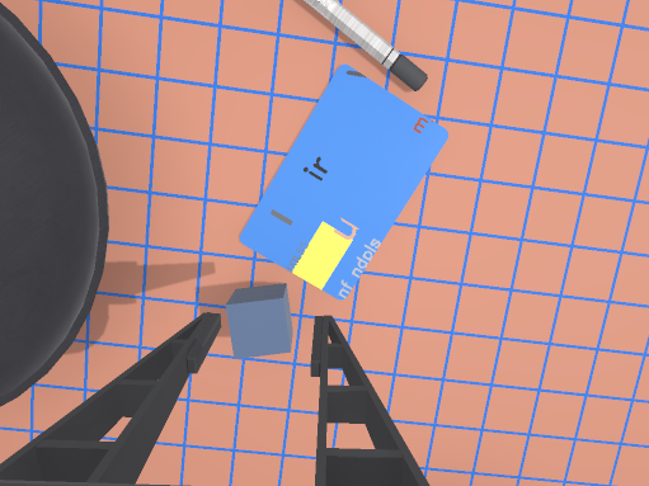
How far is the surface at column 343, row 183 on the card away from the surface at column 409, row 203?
about 30 mm

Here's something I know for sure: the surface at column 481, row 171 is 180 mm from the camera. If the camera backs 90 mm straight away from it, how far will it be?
270 mm

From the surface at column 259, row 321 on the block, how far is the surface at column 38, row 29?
about 144 mm

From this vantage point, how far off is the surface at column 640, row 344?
about 196 mm

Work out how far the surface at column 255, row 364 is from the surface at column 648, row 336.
about 182 mm

